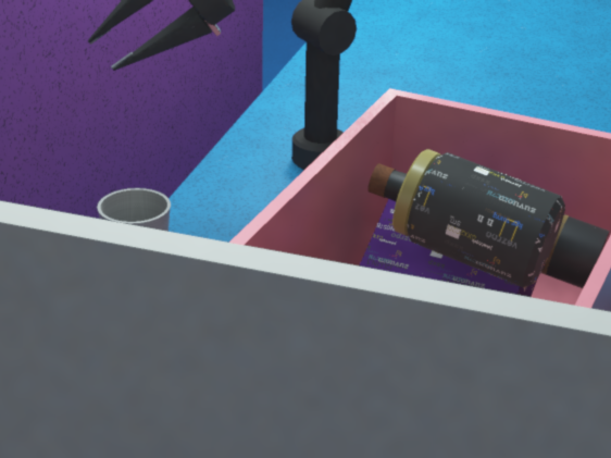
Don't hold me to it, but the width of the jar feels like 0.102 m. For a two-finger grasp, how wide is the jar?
Just about 0.087 m.
